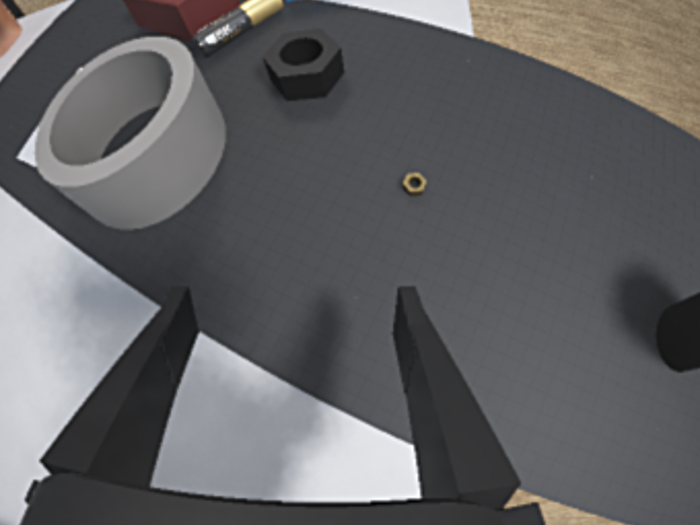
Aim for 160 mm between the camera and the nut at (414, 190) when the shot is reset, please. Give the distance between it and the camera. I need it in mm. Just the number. 183
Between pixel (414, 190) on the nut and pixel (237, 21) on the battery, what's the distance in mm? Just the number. 165
